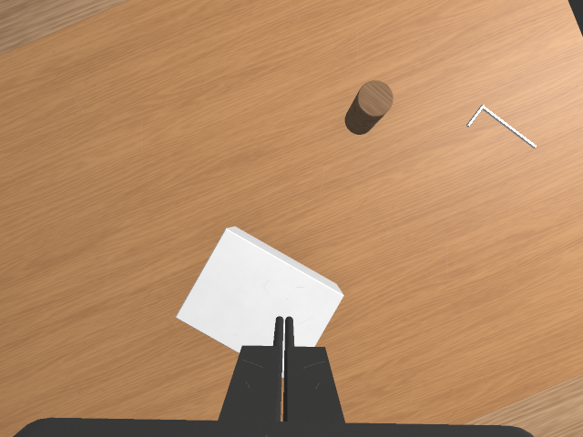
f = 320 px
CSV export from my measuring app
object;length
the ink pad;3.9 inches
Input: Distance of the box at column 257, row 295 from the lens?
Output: around 10.5 inches
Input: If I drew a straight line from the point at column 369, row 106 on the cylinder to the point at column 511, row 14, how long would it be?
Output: around 7.8 inches
